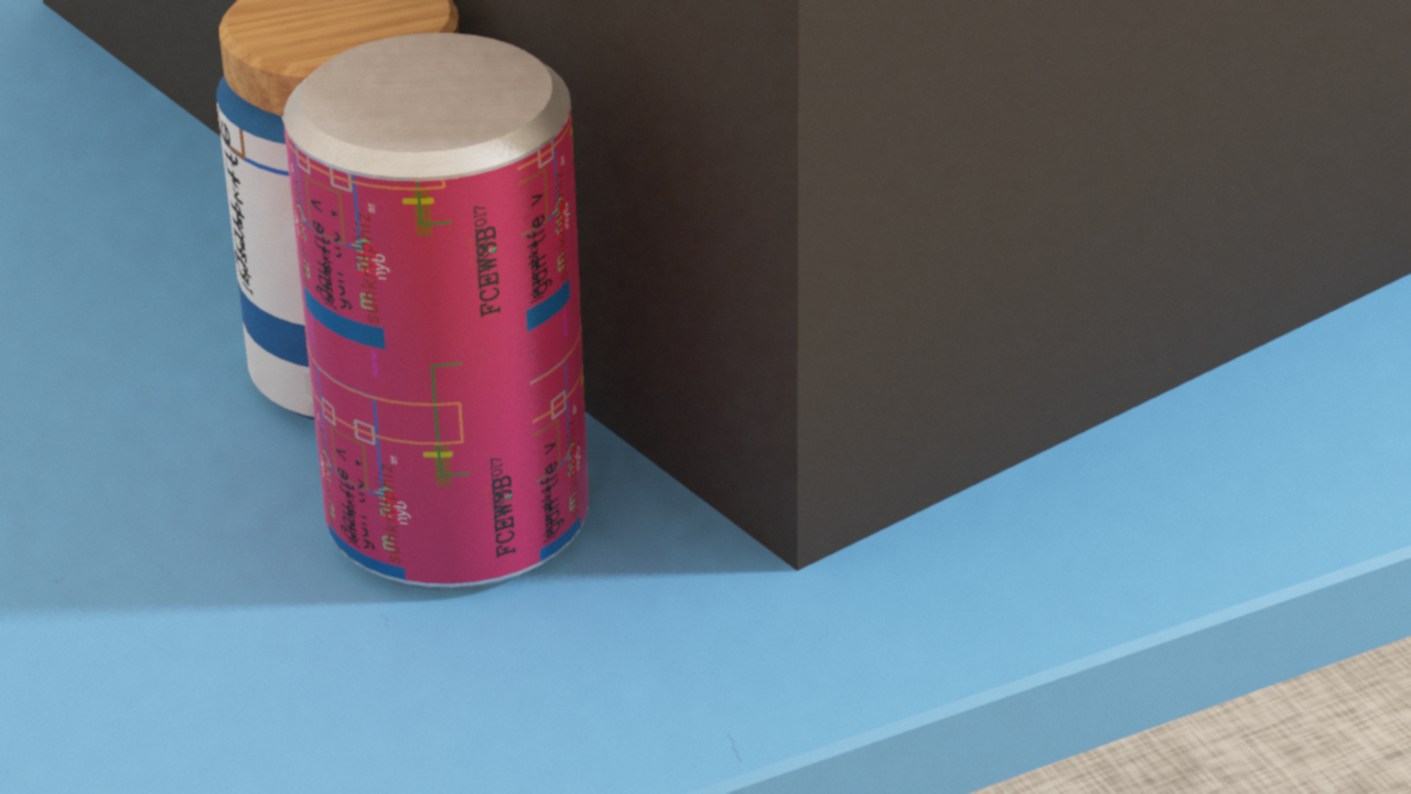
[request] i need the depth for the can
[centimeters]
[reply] 69.1
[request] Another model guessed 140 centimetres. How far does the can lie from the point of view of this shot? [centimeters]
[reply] 69.1
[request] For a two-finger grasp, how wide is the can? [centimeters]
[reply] 6.4
